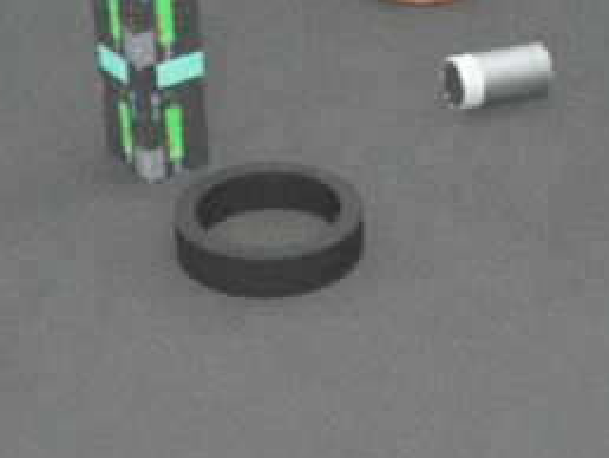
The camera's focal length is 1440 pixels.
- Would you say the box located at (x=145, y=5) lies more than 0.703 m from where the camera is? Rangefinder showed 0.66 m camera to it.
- no
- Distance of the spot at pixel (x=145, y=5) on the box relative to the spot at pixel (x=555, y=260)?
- approximately 0.218 m
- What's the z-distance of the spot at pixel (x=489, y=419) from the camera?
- approximately 0.548 m
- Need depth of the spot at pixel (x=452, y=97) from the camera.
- approximately 0.766 m
